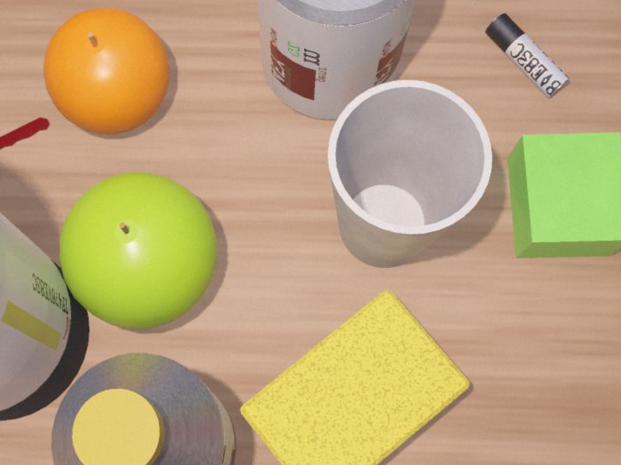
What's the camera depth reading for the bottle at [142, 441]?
0.298 m.
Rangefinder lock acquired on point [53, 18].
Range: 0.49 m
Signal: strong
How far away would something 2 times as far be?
0.98 m.
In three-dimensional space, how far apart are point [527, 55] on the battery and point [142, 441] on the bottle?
0.295 m.
